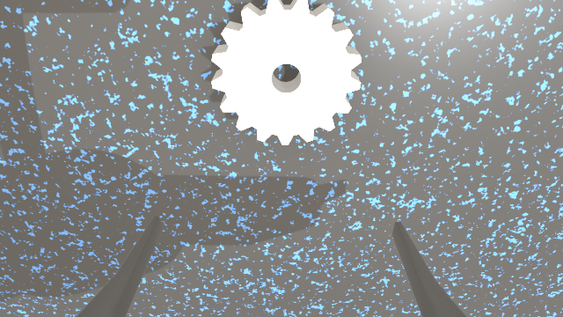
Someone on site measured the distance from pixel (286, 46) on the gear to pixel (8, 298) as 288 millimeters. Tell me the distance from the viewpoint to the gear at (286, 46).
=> 162 millimeters
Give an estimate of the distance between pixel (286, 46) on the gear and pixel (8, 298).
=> 288 millimeters
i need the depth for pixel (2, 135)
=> 203 millimeters
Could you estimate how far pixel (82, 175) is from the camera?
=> 217 millimeters
